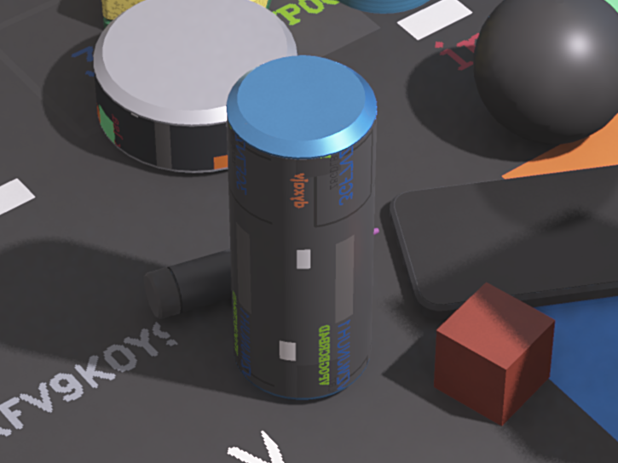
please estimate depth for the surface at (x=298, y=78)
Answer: 914 mm or so.
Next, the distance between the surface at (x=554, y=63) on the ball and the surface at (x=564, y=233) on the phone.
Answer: Around 69 mm, point to point.
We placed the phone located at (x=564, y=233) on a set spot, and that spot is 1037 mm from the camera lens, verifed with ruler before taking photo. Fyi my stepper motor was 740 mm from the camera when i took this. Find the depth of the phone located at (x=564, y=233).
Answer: The depth is 1037 mm.
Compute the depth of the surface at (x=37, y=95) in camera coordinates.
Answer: The depth is 1108 mm.
